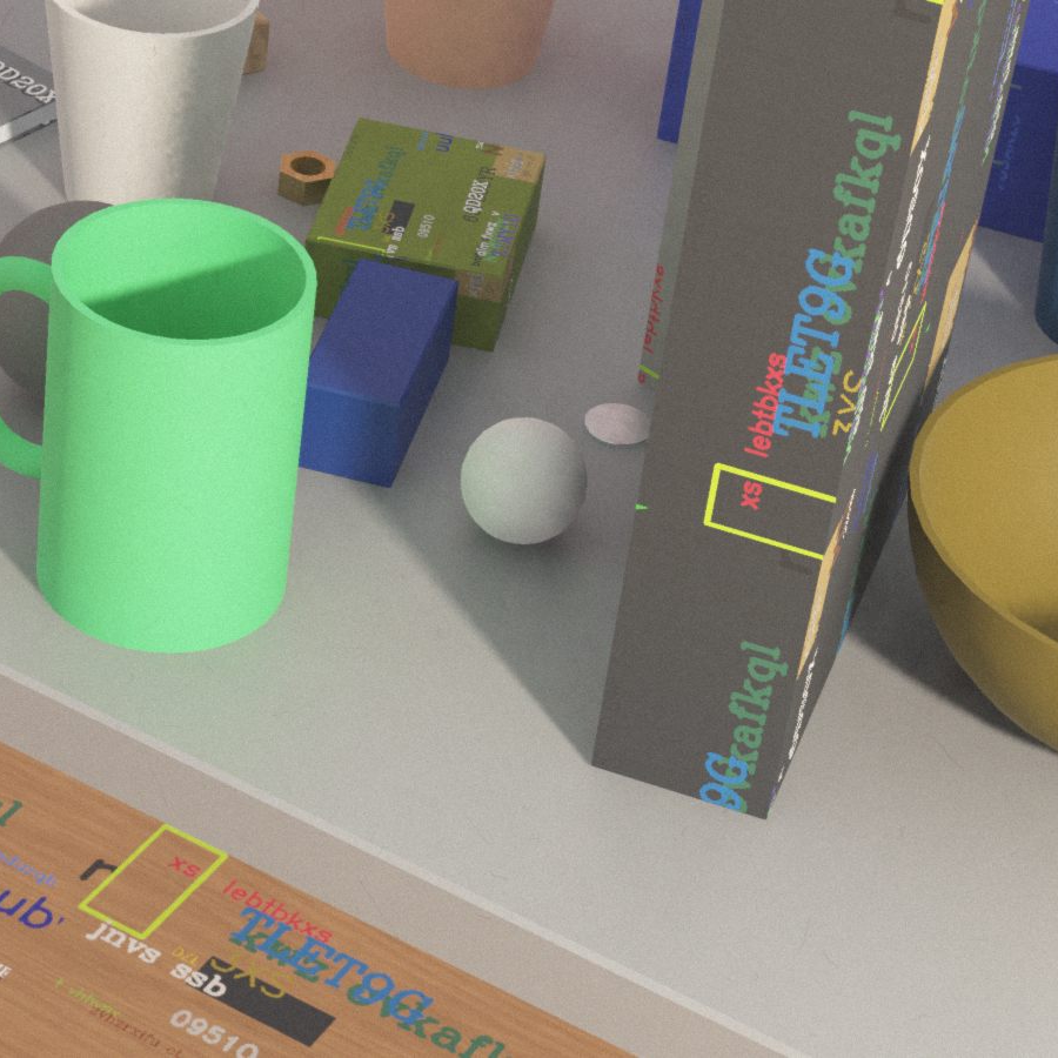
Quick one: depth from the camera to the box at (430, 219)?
roughly 122.2 centimetres

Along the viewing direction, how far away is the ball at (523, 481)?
roughly 110.8 centimetres

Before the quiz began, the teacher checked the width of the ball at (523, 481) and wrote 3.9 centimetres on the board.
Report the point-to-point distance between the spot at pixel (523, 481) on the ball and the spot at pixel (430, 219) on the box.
roughly 14.8 centimetres

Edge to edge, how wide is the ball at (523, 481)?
3.9 centimetres

